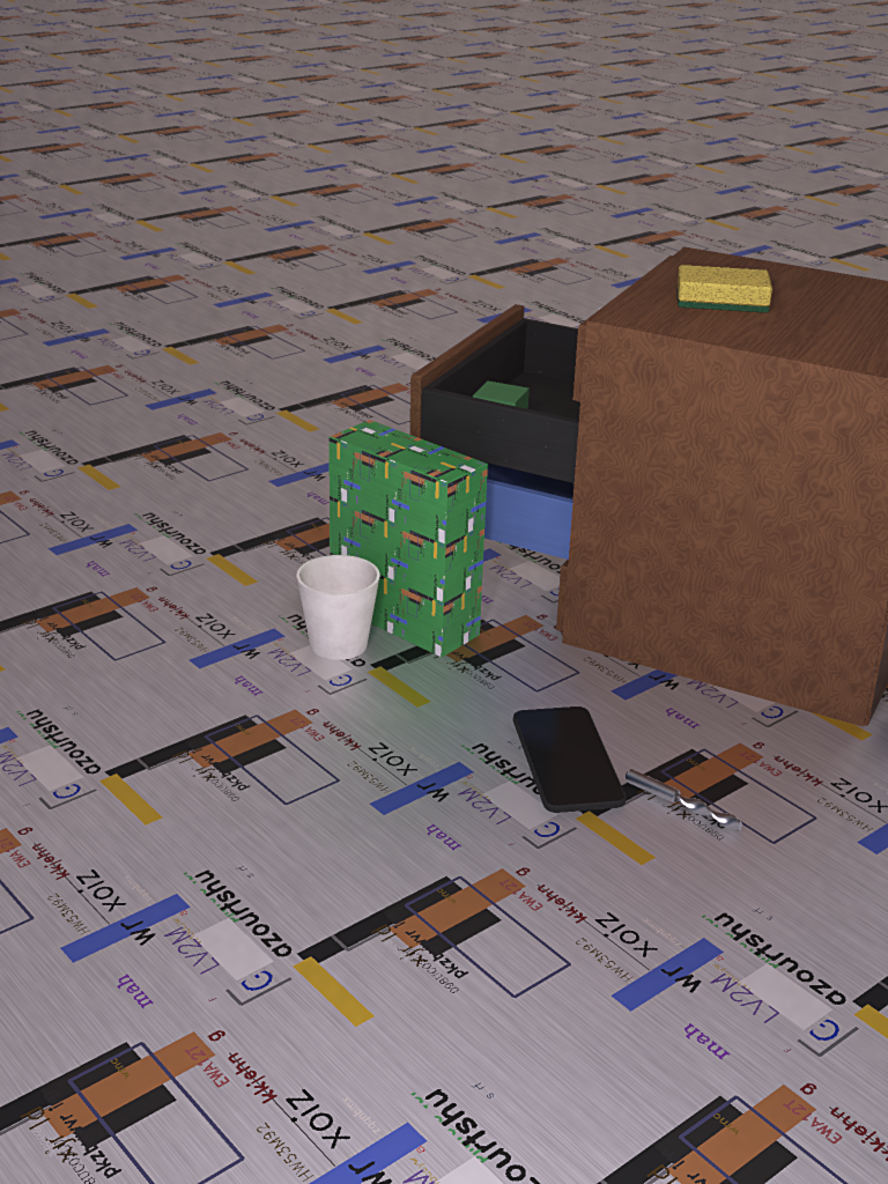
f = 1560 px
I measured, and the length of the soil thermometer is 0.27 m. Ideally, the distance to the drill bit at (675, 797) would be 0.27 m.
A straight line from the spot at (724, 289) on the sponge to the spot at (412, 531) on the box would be 0.39 m long.
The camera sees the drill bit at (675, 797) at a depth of 1.4 m.
